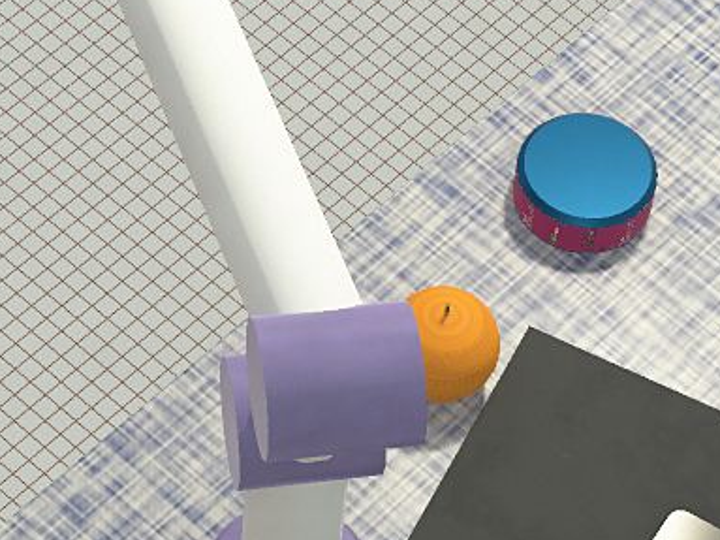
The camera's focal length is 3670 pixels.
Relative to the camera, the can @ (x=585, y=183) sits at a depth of 2.19 m.
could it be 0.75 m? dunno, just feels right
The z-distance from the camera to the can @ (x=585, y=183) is 2.19 m.
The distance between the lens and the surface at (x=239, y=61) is 1.85 m.
